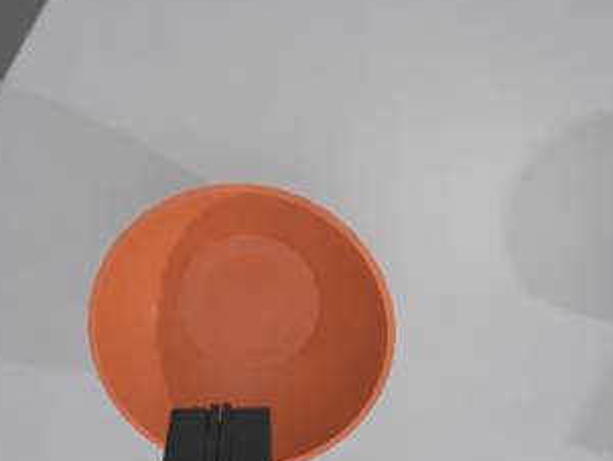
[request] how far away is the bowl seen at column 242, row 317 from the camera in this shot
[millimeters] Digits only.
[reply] 268
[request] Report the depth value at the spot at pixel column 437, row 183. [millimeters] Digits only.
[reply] 262
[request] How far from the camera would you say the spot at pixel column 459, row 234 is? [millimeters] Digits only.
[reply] 266
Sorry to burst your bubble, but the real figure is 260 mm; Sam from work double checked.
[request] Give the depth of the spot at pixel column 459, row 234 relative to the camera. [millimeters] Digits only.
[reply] 260
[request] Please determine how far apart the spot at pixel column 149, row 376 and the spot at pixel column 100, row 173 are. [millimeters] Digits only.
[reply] 90
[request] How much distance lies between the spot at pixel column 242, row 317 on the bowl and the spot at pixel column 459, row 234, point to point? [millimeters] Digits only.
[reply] 101
